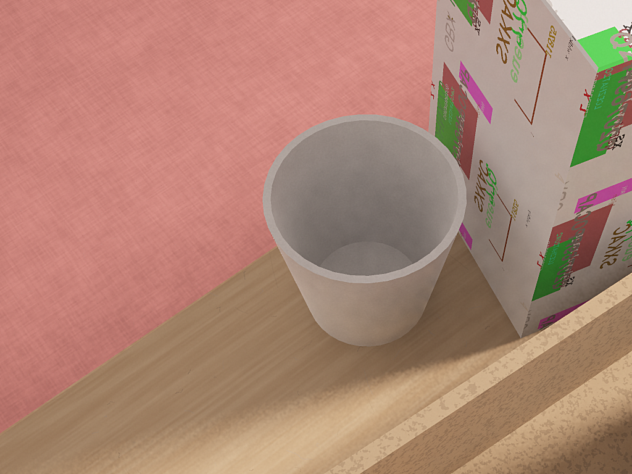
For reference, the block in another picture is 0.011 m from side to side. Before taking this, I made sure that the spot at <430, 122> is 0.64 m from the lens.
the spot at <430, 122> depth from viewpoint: 0.64 m.
